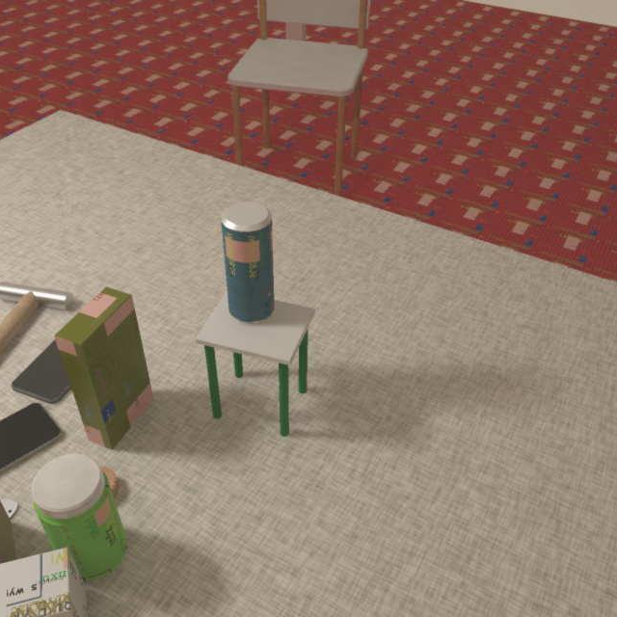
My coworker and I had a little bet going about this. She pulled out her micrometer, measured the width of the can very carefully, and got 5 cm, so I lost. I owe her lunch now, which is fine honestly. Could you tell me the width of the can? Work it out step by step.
Real size ≈ 5.0 cm (your figure)
So the width is 5.0 cm.
